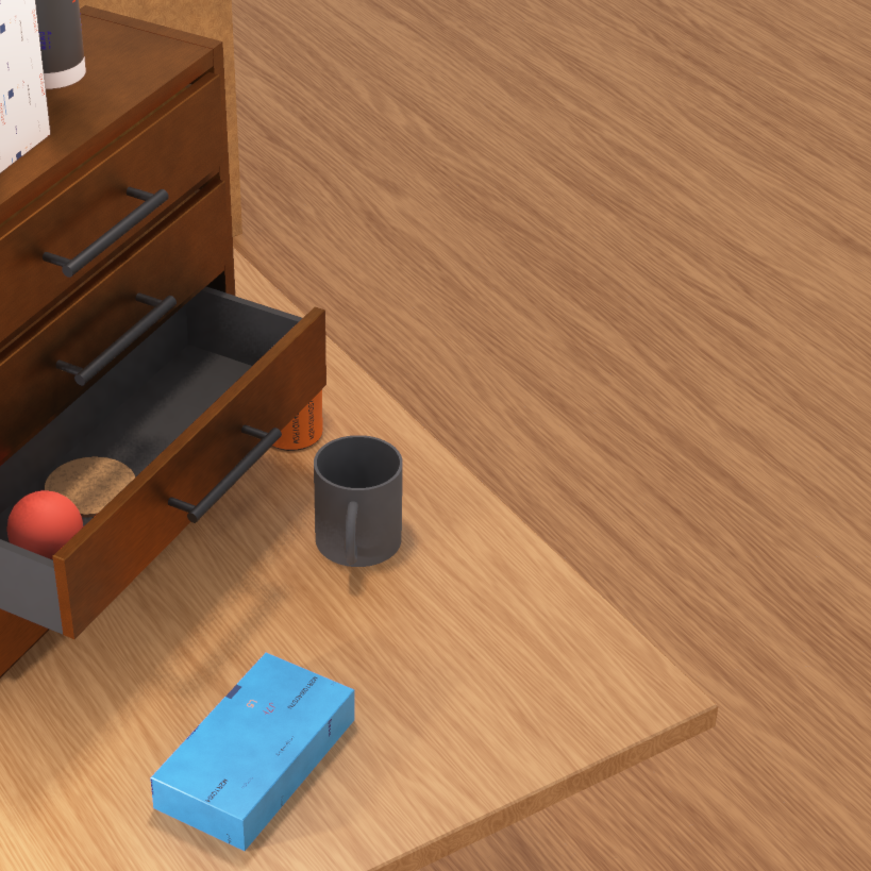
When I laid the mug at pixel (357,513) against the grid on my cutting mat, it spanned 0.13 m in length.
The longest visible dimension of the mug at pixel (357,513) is 0.13 m.
